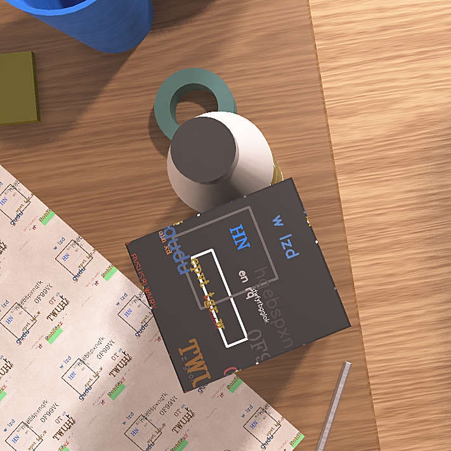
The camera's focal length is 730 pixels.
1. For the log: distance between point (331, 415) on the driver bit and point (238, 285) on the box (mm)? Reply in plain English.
As the crow flies, point (331, 415) on the driver bit to point (238, 285) on the box is 217 mm.
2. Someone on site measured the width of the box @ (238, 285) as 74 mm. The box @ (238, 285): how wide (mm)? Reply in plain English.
The box @ (238, 285) measures 74 mm across.
